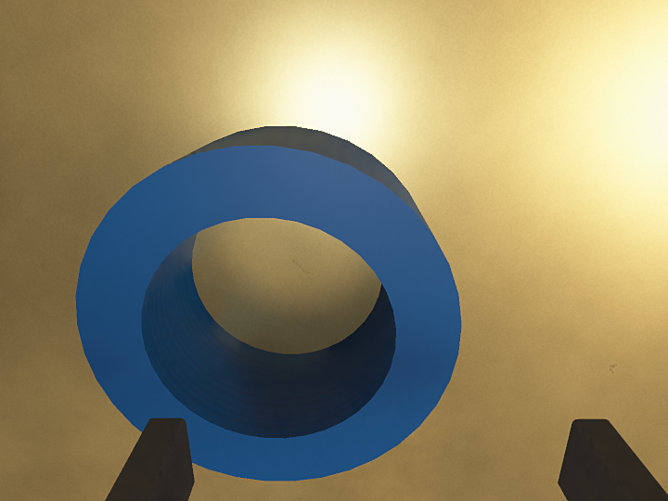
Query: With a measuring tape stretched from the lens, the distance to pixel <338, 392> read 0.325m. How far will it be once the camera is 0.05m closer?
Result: 0.275m.
